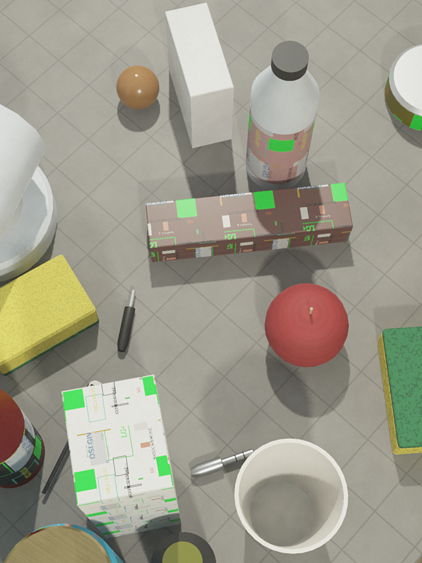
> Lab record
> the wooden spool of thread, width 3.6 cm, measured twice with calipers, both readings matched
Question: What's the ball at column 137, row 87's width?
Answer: 4.2 cm

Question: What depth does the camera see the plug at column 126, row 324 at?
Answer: 88.8 cm

